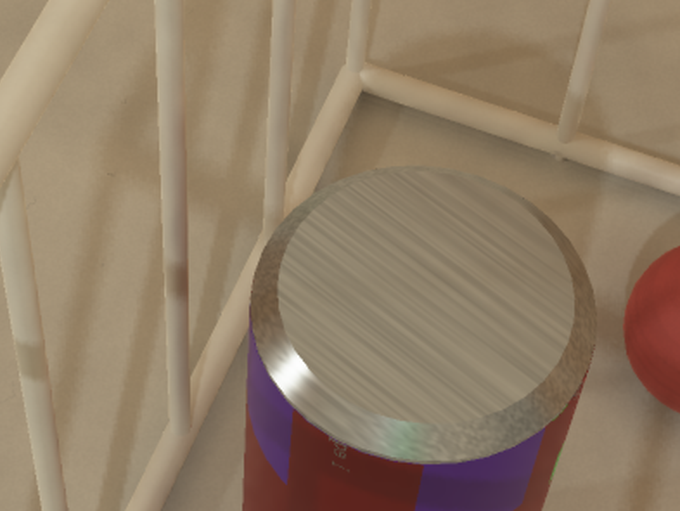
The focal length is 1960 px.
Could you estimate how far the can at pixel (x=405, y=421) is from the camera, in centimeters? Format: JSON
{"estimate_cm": 28.5}
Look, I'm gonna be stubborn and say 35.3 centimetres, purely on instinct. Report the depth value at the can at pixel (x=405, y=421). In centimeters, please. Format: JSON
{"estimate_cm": 28.5}
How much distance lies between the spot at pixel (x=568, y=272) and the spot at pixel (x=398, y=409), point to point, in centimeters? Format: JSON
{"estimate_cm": 3.6}
